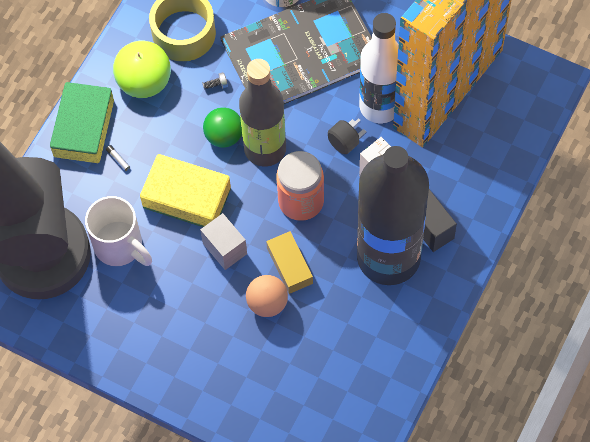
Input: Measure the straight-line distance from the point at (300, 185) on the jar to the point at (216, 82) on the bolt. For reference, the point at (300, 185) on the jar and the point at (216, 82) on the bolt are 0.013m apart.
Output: I think there's been a mix-up: it looks like 0.25m, not 0.013m.
